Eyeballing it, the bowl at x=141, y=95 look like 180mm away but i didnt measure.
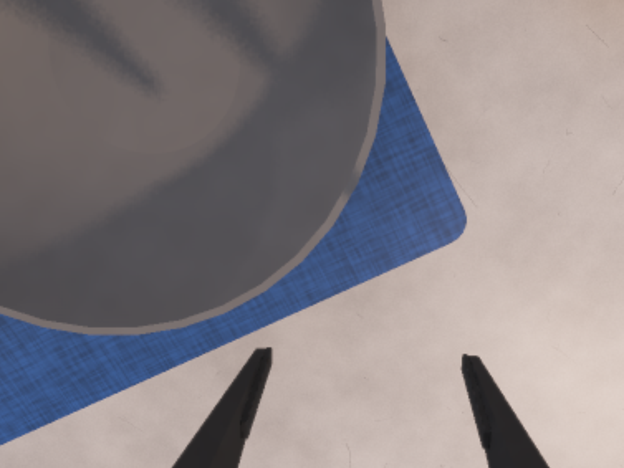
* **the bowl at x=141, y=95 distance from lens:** 231mm
